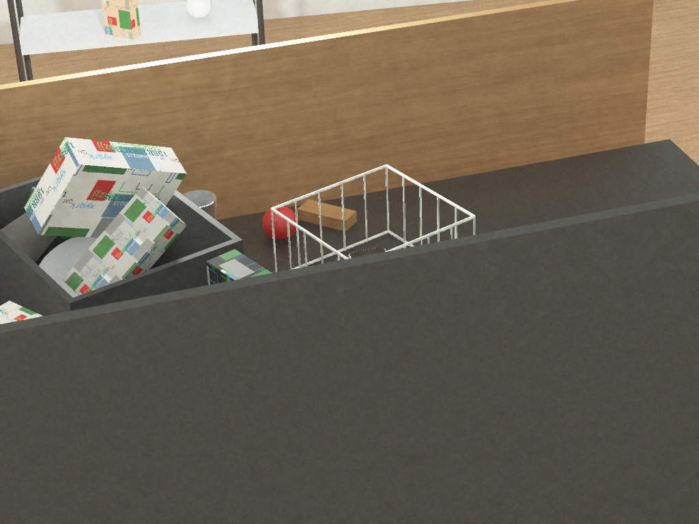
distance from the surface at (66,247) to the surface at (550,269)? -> 0.91 m
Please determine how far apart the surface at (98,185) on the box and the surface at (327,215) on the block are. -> 0.57 m
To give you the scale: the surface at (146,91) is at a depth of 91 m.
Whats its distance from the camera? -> About 2.99 m, going by the photo. Is 91 m a typo?
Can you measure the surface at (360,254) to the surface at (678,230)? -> 0.81 m
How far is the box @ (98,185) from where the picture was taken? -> 2.52 m
